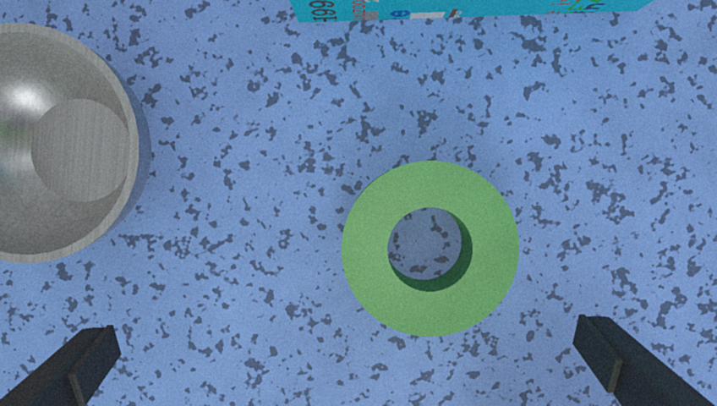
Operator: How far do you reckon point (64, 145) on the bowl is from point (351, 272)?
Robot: around 5.1 inches
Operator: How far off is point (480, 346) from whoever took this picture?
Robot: around 7.1 inches
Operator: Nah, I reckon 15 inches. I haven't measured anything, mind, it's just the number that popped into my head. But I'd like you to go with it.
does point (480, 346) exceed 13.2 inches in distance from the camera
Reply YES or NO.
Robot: NO
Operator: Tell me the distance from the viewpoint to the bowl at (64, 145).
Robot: around 6.9 inches
